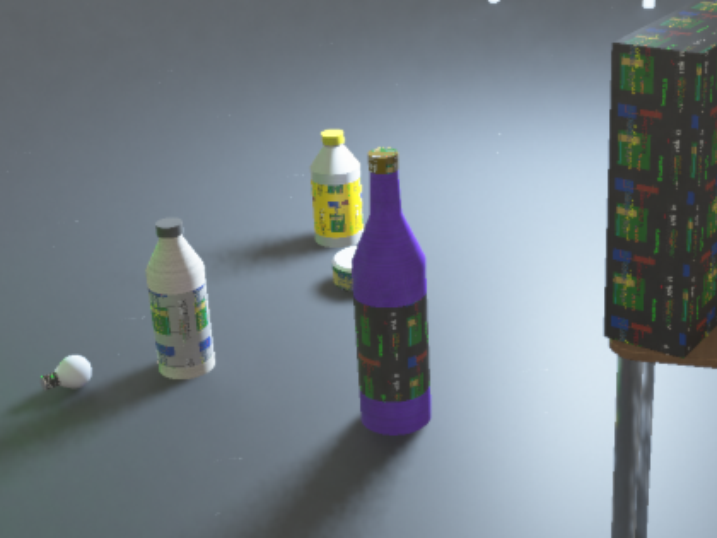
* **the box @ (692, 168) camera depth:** 828 millimeters.
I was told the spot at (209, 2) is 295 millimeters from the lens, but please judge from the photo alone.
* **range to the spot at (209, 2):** 3240 millimeters.
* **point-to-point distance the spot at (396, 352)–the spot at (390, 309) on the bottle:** 49 millimeters.
